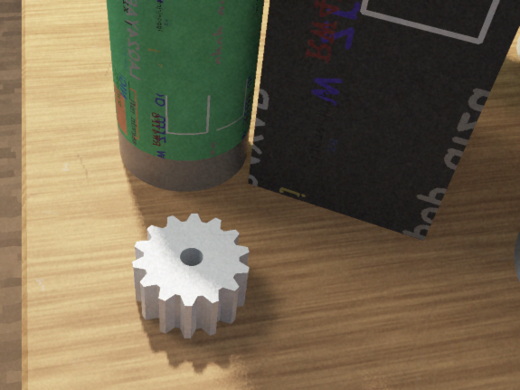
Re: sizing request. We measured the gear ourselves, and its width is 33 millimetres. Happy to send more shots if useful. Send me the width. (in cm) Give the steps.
Real size ≈ 3.3 cm (as stated)
No estimate is needed, so the answer is 3.3 cm.
